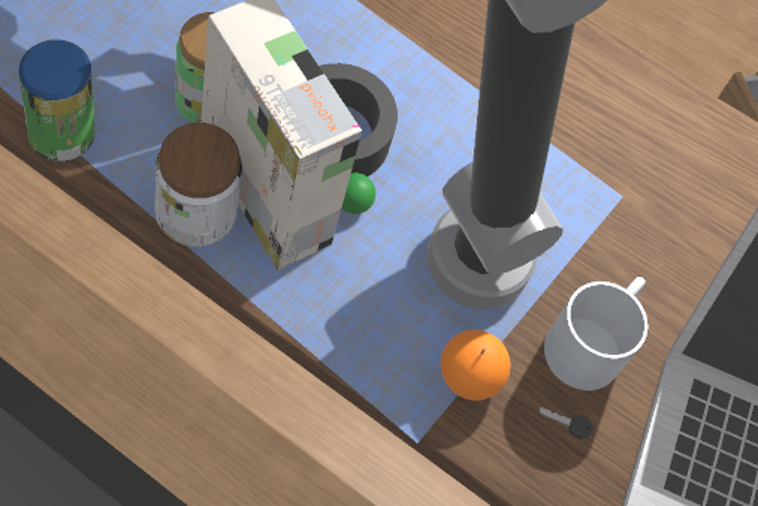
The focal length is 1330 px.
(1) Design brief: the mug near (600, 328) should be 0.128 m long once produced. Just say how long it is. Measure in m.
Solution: around 0.108 m
